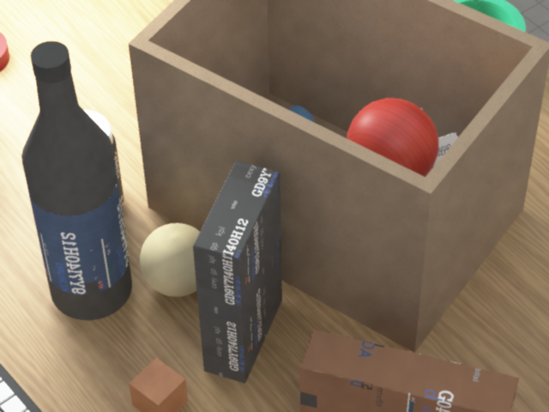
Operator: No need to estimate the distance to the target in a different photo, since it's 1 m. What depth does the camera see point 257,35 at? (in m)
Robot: 1.48 m.
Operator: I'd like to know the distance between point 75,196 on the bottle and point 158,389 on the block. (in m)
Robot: 0.18 m.
